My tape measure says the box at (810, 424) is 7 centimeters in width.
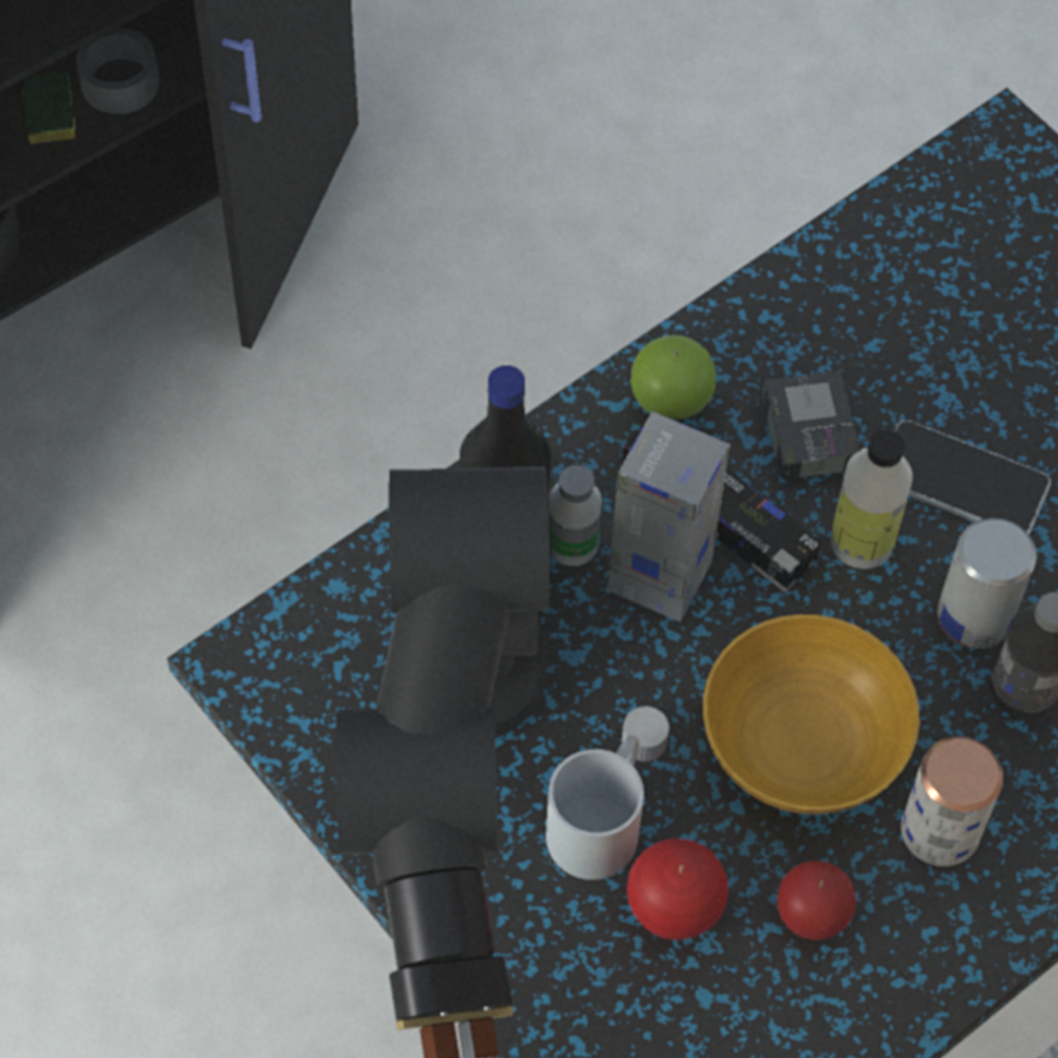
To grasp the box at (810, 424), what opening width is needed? 7 centimeters
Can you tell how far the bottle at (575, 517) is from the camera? roughly 221 centimeters
